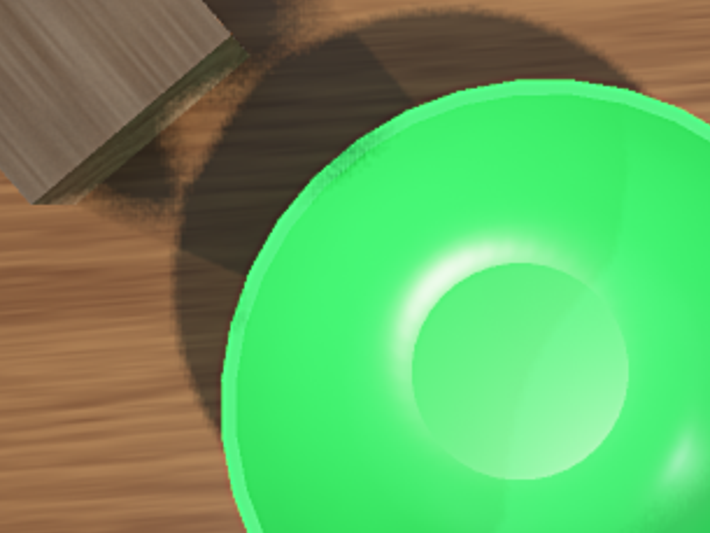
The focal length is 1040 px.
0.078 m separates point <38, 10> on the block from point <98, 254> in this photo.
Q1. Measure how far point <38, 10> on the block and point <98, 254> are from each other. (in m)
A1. 0.078 m, as you mentioned.

